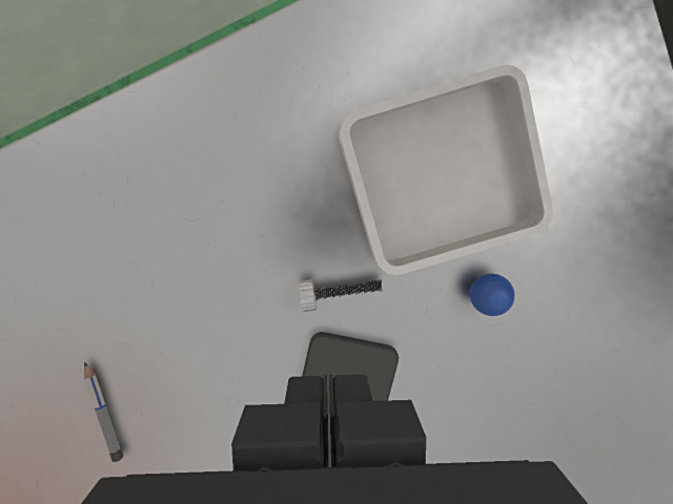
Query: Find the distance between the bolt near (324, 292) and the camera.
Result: ~12.8 inches
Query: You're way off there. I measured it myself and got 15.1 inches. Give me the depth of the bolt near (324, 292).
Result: 15.1 inches
